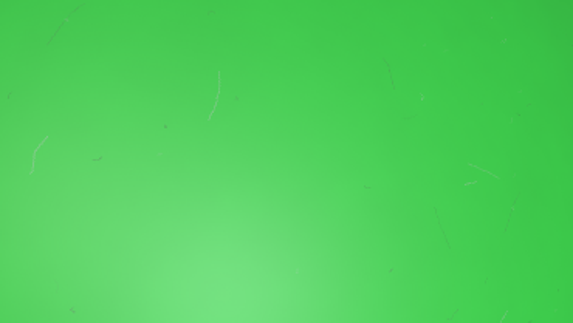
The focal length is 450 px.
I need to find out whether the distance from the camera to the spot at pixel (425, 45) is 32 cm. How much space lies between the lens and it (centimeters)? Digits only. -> 23
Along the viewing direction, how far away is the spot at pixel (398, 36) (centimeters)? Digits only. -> 22.5
